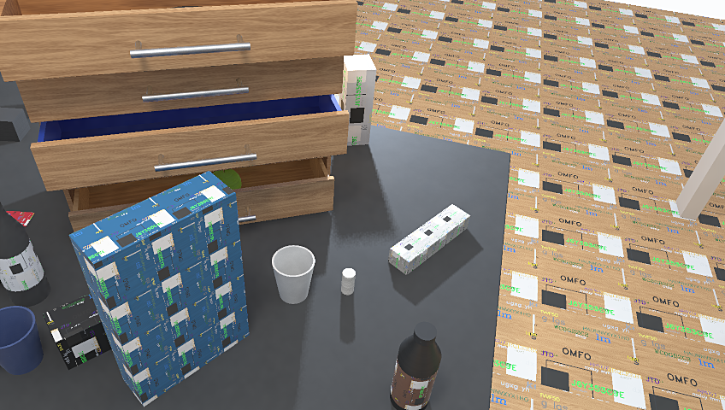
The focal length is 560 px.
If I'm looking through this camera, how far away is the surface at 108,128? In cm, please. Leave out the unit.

98.2

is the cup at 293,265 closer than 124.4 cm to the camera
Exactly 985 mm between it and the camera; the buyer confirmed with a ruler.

Yes.

